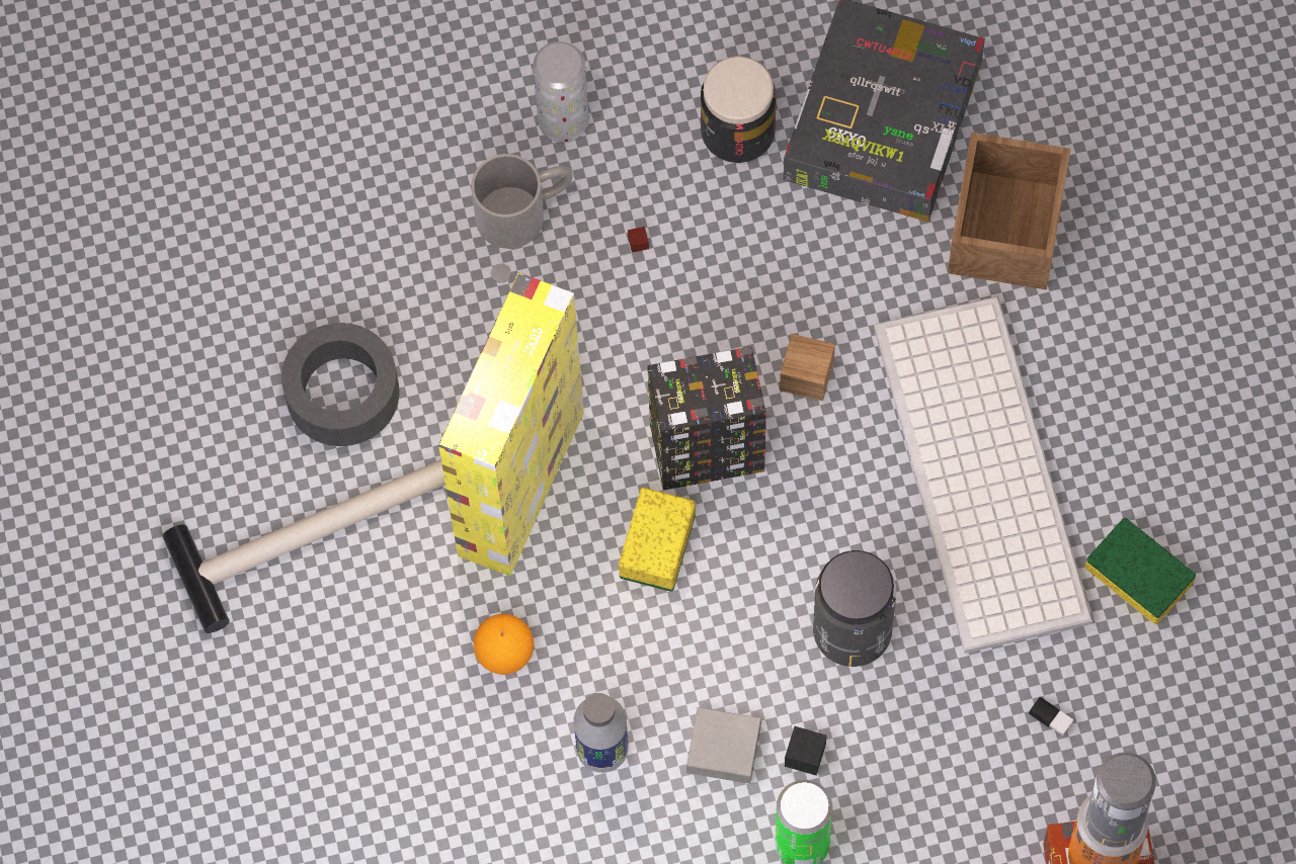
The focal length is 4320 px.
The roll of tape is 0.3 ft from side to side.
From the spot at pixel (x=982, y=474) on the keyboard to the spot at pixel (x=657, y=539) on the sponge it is 0.9 ft.
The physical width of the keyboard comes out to 0.3 ft.
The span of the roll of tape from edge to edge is 0.3 ft.
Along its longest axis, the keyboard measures 1 ft.
